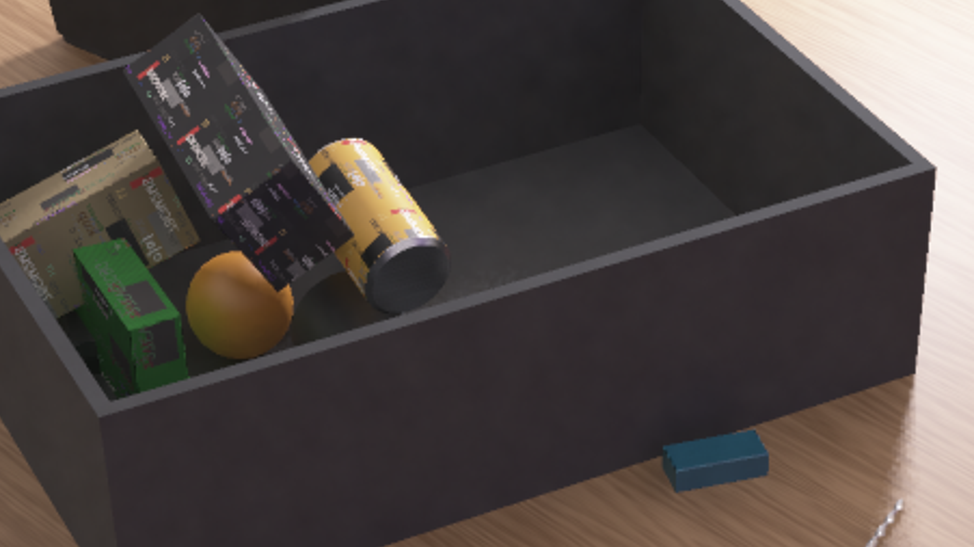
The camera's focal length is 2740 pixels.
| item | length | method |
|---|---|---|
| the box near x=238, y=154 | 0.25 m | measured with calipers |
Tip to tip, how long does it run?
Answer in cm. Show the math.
Physical size ≈ 25.0 cm (as stated)
So the length is 25.0 cm.
